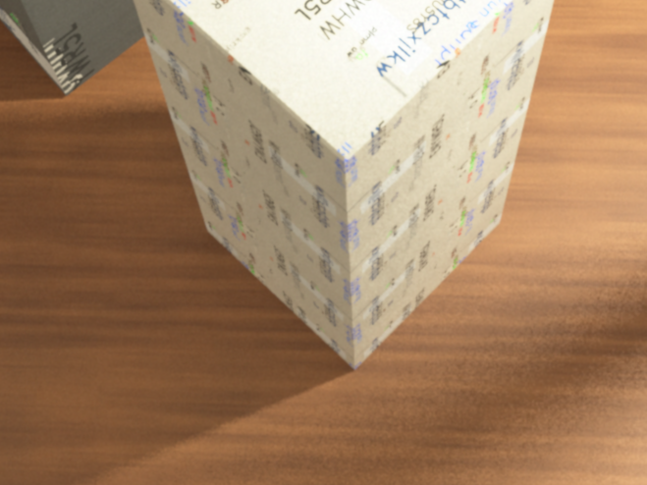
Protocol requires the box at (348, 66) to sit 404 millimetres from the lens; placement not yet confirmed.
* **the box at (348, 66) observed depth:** 355 millimetres
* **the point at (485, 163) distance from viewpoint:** 466 millimetres
